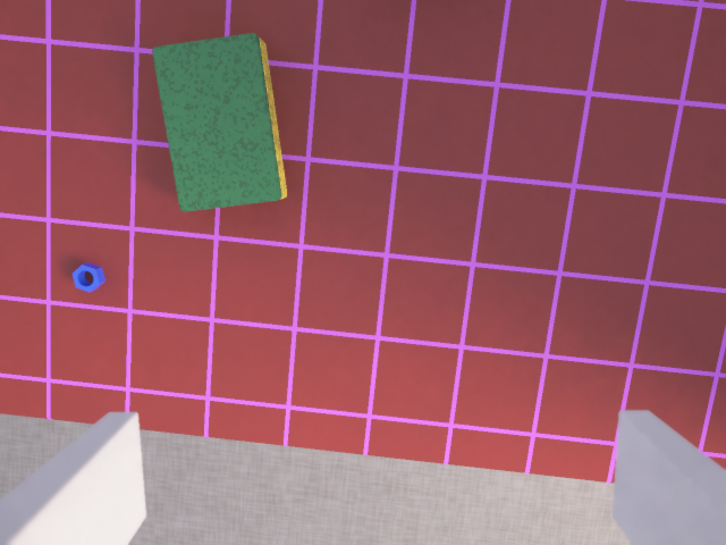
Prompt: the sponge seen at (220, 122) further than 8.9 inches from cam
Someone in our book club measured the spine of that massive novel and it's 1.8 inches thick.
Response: yes

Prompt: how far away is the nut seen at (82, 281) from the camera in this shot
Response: 15.3 inches

